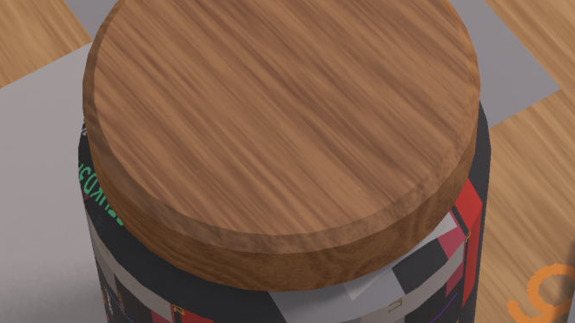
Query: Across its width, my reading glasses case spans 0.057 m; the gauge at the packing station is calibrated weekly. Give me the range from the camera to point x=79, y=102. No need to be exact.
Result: 0.44 m
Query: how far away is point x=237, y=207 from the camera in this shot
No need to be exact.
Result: 0.3 m
